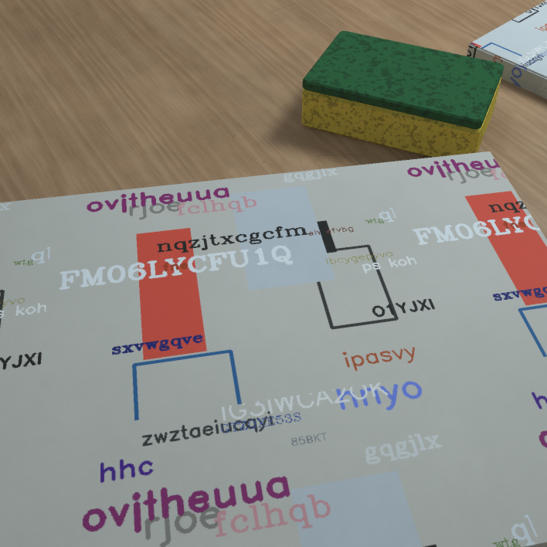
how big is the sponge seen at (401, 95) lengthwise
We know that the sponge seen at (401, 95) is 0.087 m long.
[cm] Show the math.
Actual span ≈ 8.7 cm, as given
No estimate is needed, so the answer is 8.7 cm.
